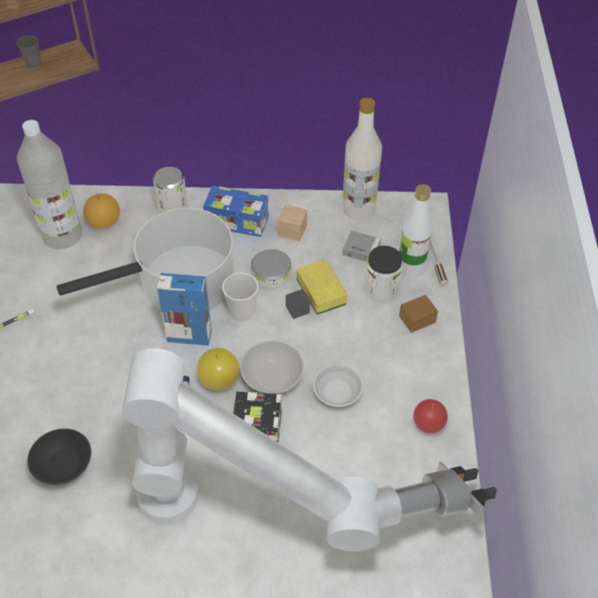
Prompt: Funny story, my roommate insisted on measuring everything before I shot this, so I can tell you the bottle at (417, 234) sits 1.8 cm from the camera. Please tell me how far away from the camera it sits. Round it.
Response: I think there's been a mix-up: it looks like 1.8 metres, not 1.8 cm.

